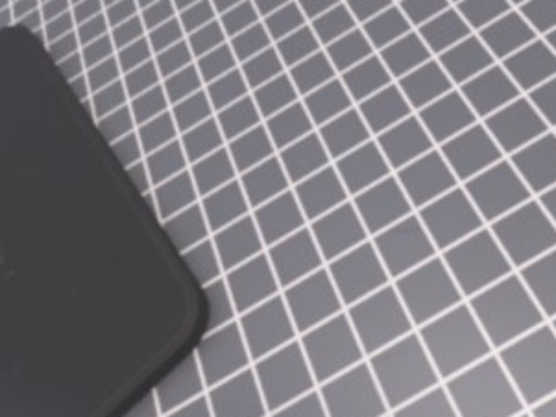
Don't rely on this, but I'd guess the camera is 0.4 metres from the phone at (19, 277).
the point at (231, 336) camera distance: 0.16 metres
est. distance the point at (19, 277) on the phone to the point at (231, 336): 0.06 metres
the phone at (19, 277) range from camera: 0.19 metres
